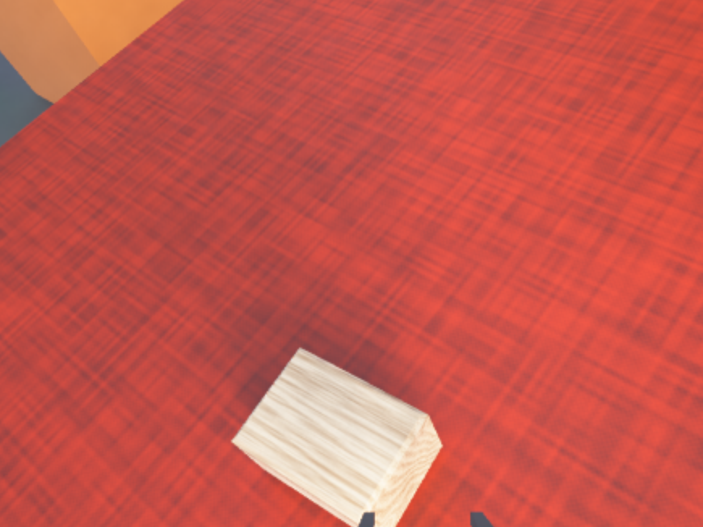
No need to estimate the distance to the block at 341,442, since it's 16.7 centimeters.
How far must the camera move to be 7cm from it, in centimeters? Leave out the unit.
9.7

